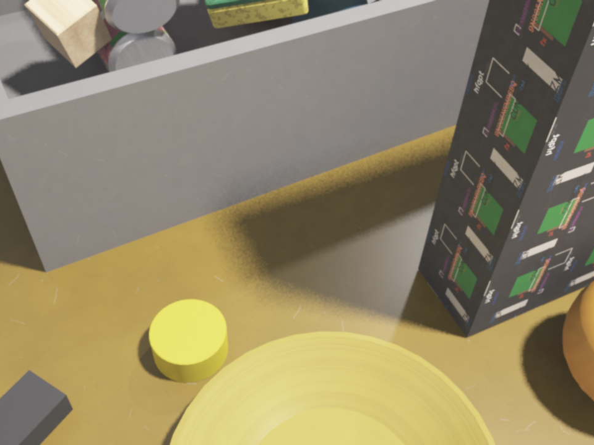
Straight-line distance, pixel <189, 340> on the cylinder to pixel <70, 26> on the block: 234 millimetres.
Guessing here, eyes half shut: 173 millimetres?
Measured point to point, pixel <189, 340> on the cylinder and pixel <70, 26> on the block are 234 millimetres apart.
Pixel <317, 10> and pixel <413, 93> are 106 millimetres apart.
